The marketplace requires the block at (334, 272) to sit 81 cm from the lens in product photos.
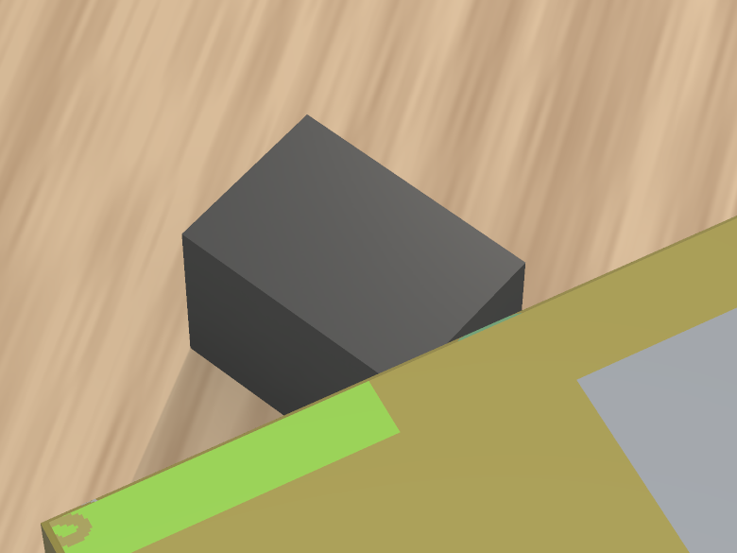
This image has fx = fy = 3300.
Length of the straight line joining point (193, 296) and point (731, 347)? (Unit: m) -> 0.31
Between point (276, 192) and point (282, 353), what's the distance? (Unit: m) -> 0.034
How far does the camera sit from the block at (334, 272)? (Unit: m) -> 0.681
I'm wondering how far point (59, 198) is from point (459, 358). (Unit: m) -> 0.352
